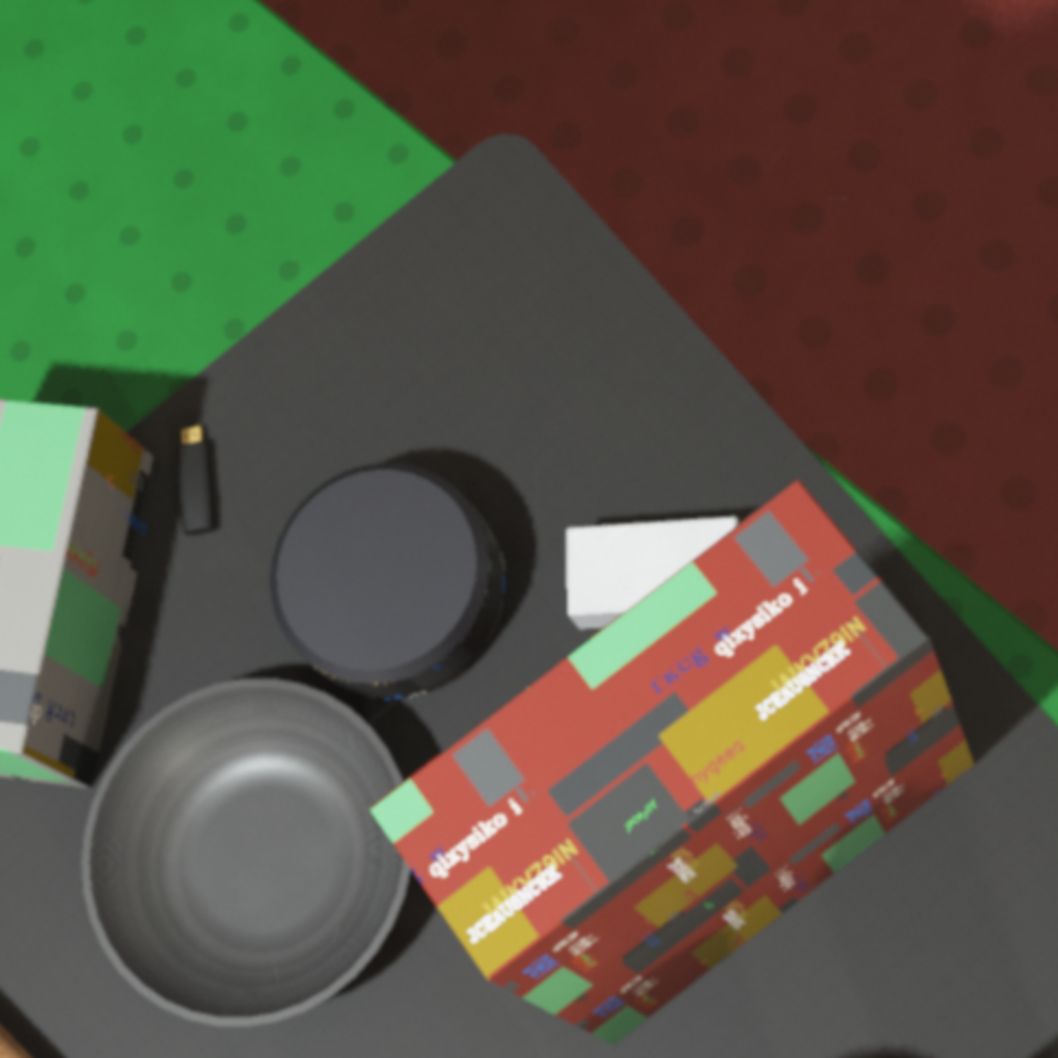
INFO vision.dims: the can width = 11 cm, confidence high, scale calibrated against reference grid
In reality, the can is 11 cm wide.
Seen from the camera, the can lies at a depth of 126.3 cm.
